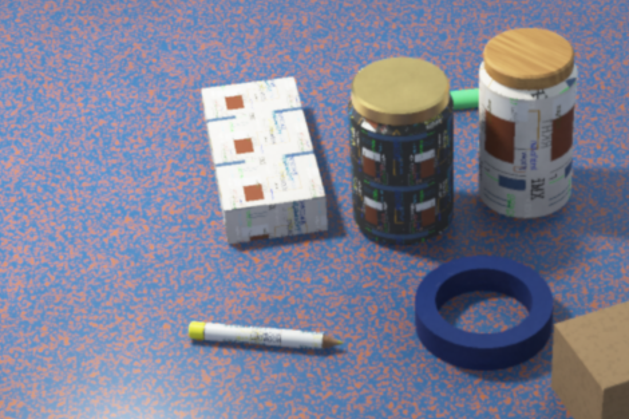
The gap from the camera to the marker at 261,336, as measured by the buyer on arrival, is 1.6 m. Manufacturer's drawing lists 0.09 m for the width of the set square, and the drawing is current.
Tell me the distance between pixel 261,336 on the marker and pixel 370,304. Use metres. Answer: 0.12
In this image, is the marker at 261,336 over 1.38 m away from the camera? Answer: Yes.
